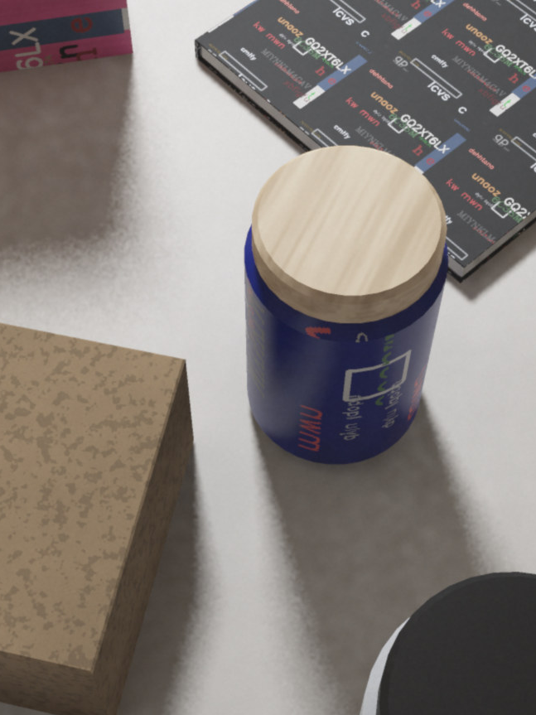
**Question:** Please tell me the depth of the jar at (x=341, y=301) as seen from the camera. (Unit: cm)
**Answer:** 39.9 centimetres

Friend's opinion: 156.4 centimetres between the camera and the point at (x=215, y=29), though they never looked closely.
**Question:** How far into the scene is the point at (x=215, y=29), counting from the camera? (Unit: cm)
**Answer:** 59.2 centimetres

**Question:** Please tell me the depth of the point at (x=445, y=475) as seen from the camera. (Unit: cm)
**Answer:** 49.5 centimetres

